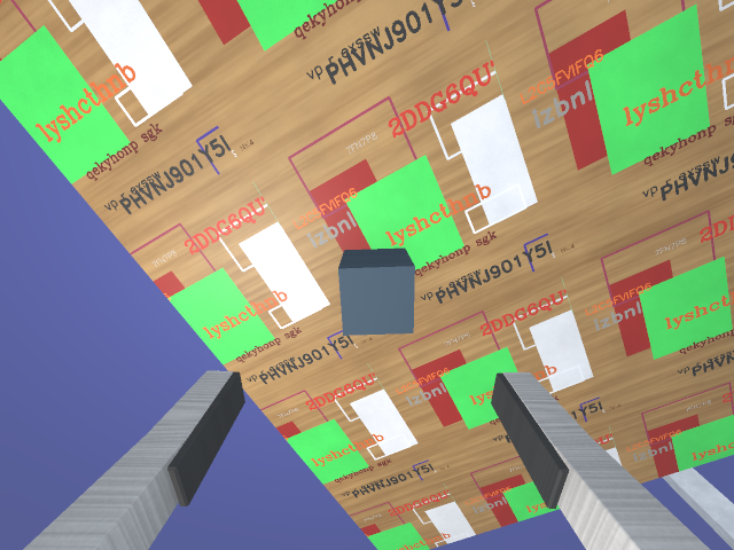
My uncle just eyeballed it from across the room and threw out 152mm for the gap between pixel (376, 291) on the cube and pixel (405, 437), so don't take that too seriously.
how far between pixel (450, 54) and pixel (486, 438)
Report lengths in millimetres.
366
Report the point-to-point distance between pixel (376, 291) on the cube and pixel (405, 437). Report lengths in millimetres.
209
